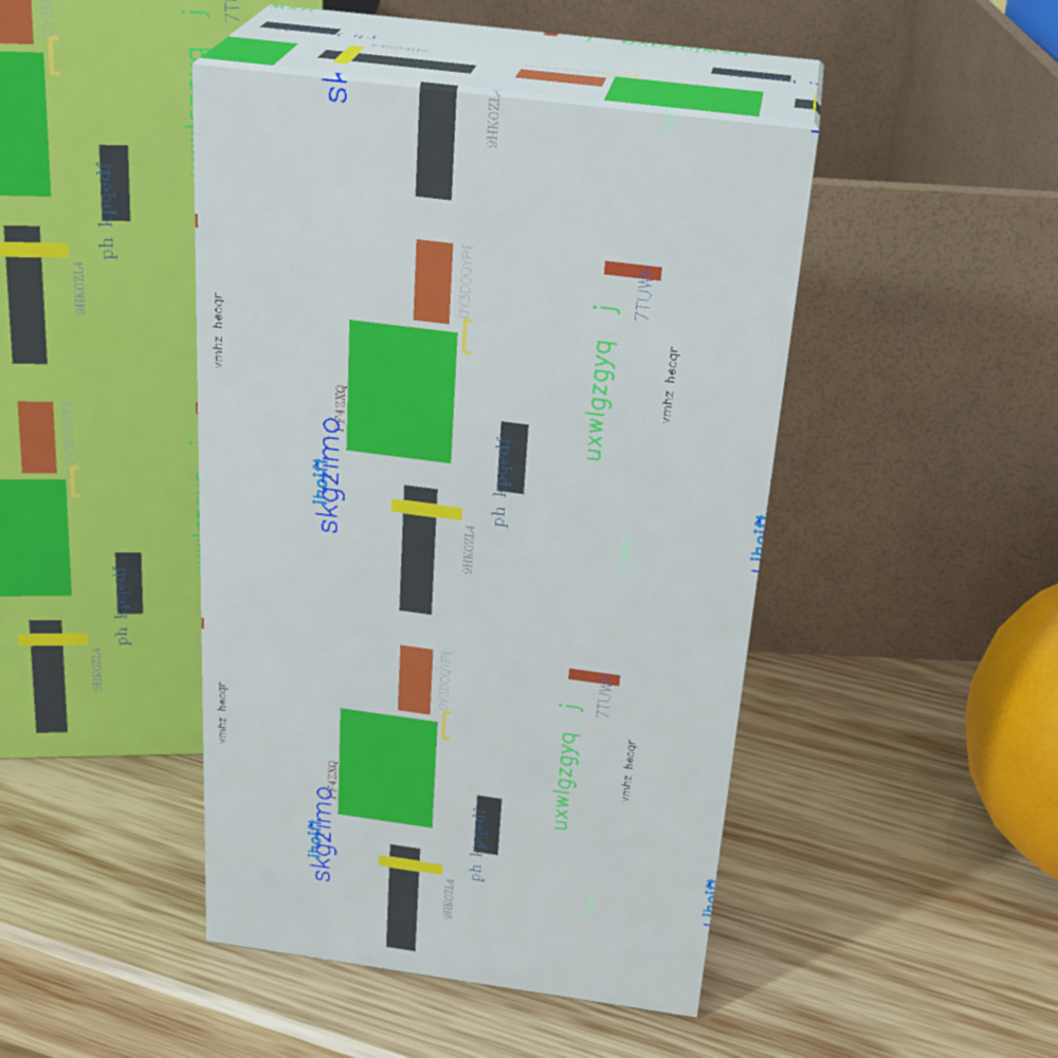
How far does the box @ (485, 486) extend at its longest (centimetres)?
17.2
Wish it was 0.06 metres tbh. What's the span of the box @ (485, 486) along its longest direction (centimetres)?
17.2
